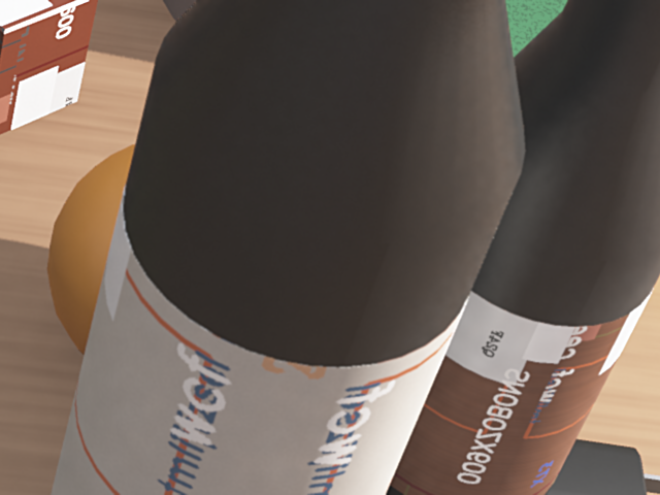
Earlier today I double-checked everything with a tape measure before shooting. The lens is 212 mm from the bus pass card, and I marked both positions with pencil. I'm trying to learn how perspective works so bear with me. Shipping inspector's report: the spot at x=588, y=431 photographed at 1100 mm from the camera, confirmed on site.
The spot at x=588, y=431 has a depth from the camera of 1100 mm.
